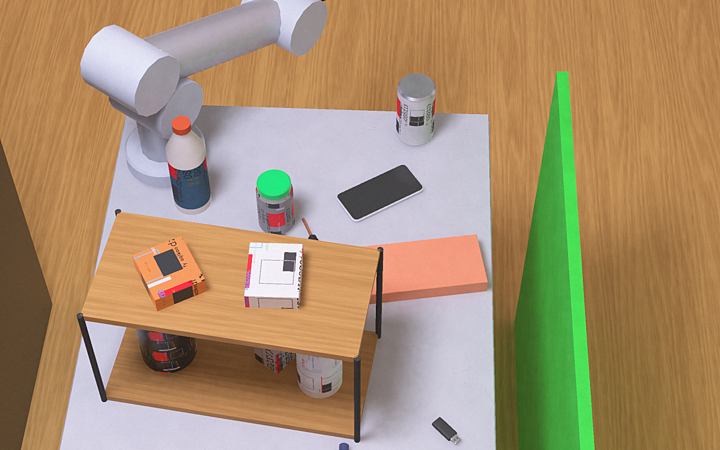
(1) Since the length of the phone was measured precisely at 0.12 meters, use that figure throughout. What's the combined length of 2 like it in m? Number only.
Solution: 0.24
